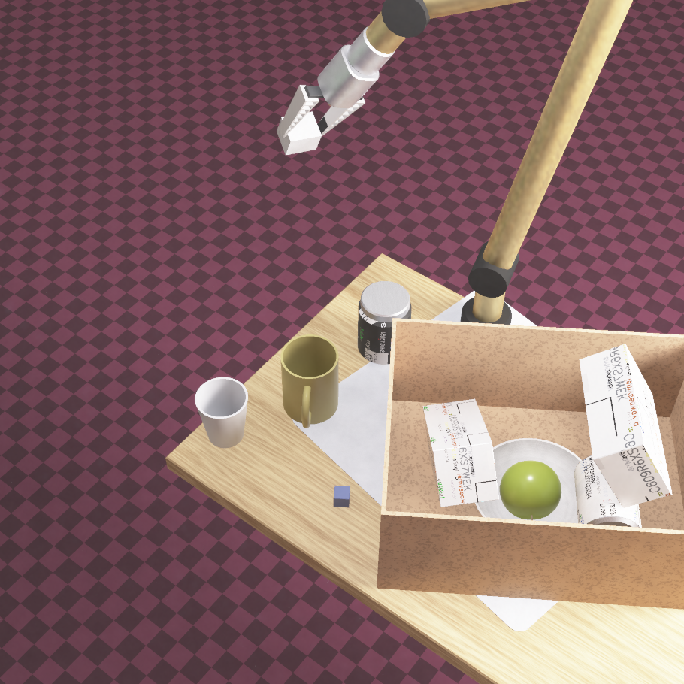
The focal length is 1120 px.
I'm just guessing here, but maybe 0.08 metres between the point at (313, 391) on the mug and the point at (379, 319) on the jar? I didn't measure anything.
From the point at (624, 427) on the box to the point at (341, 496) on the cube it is 0.38 metres.
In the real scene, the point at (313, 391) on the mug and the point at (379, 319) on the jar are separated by 0.14 metres, point to point.
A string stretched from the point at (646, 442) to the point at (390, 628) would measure 1.05 metres.
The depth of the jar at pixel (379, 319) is 1.55 metres.
